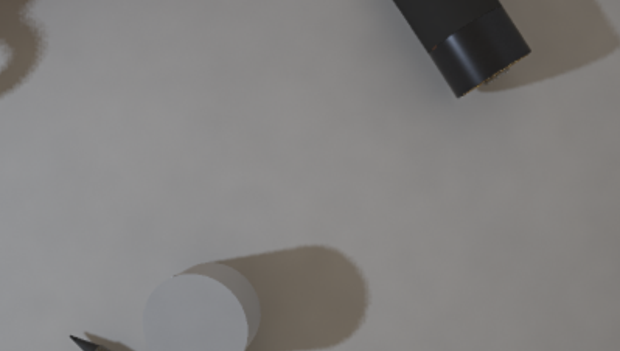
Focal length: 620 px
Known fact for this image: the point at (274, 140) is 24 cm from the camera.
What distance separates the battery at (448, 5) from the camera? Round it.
The camera is 20 cm from the battery at (448, 5).
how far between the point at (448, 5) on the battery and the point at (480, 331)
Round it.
13 cm
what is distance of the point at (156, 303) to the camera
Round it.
21 cm.
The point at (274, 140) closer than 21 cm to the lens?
no
